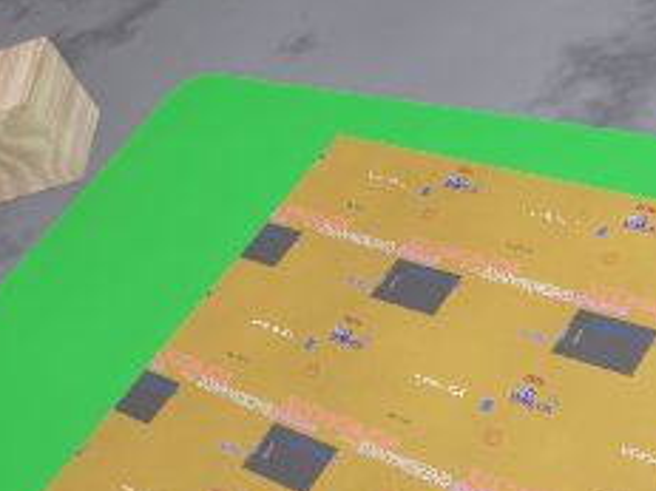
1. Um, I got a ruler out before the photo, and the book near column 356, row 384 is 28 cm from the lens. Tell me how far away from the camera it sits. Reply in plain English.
It's 28 cm away.
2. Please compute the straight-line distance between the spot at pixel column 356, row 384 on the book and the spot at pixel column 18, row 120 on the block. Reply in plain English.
I get 18.6 cm.
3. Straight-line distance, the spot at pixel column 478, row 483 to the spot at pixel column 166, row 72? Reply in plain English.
It comes to 25.7 cm.
